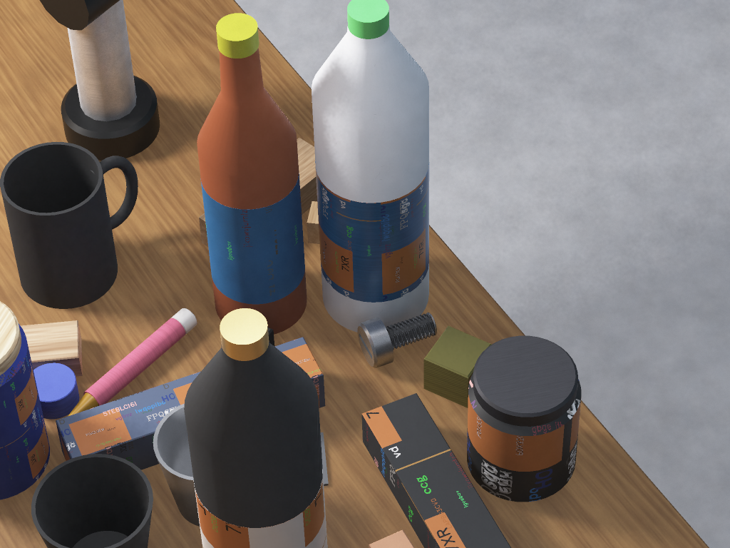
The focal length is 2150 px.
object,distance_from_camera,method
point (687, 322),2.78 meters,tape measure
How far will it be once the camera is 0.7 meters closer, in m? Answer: 2.08 meters
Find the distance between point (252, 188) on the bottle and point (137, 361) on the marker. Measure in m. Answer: 0.19 meters
